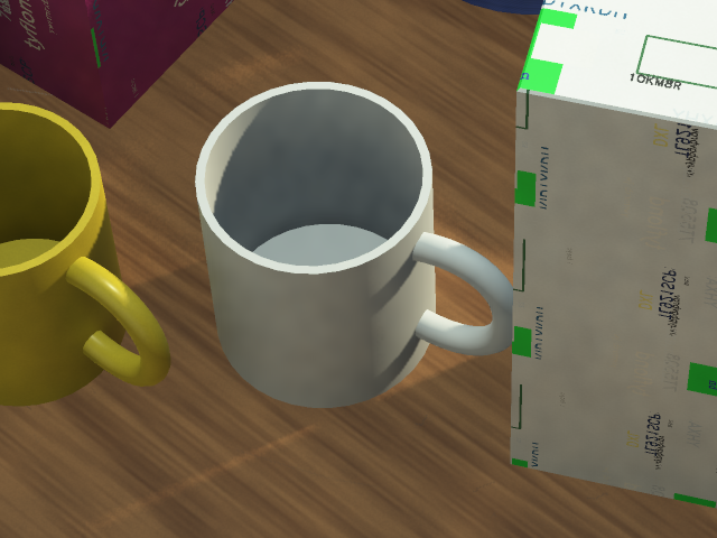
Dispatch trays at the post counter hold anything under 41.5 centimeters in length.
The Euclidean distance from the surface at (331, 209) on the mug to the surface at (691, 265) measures 20.2 centimeters.
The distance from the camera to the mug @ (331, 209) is 94.7 centimeters.
